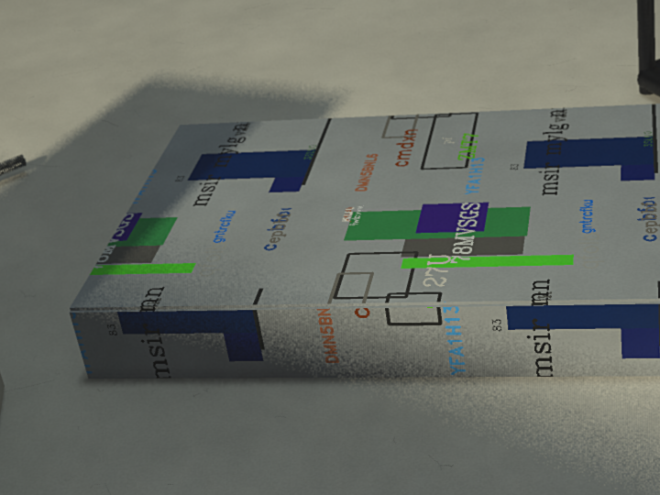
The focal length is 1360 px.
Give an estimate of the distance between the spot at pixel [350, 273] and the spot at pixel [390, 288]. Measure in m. ~0.015 meters
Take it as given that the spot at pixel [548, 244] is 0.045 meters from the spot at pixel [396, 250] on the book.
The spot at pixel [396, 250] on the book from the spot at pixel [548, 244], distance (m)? 0.045 meters
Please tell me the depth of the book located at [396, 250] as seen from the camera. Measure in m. ~0.406 meters
